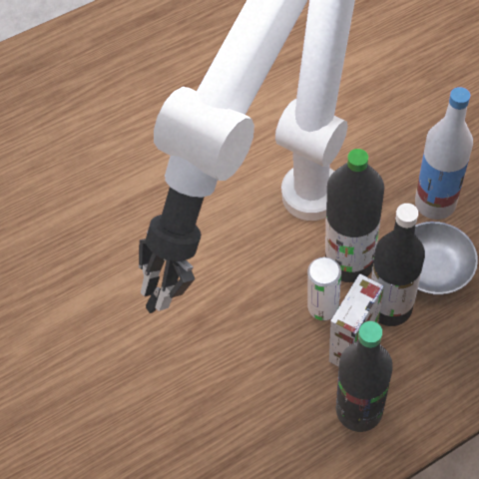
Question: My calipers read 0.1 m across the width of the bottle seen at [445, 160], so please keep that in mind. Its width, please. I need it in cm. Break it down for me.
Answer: Real size = 10.0 cm, as given
There's nothing to calculate: the width is 10.0 cm.
